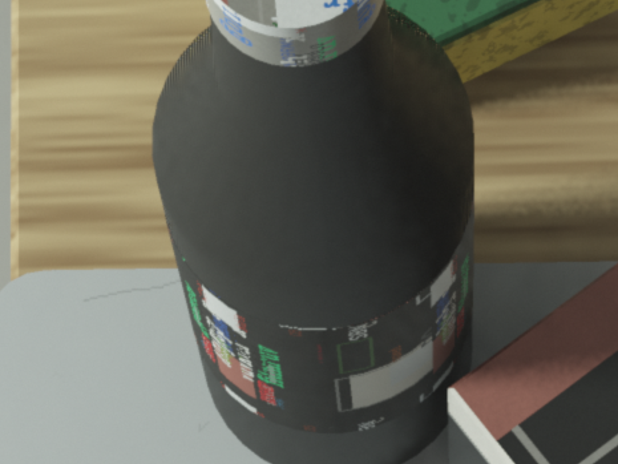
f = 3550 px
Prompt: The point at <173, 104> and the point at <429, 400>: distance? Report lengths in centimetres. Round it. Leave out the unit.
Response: 13

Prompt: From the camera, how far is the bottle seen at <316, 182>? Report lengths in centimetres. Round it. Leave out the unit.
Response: 62

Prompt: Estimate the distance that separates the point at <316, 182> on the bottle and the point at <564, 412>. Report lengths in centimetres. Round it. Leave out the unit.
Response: 11

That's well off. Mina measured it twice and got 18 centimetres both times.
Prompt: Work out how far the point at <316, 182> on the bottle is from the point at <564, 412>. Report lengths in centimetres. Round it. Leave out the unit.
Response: 18

